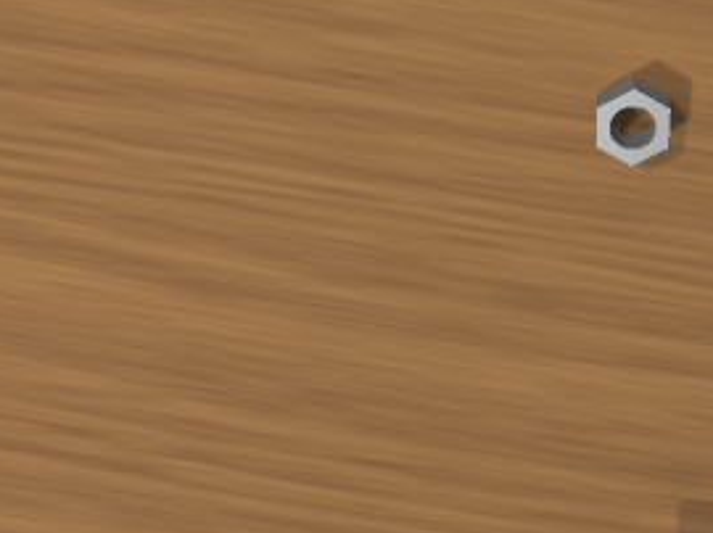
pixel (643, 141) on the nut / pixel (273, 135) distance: 0.069 m
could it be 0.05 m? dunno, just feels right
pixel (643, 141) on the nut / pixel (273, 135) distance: 0.069 m
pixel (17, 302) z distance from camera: 0.257 m
